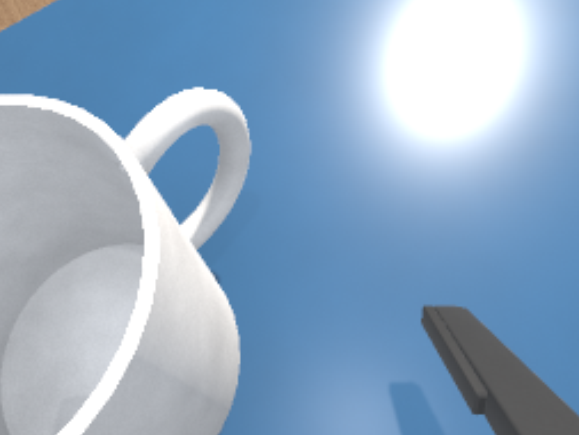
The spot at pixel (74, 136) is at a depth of 5.2 inches.
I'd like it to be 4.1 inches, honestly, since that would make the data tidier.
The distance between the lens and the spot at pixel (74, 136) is 5.2 inches.
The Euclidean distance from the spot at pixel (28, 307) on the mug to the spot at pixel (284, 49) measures 6 inches.
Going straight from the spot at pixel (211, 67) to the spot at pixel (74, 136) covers 4.9 inches.
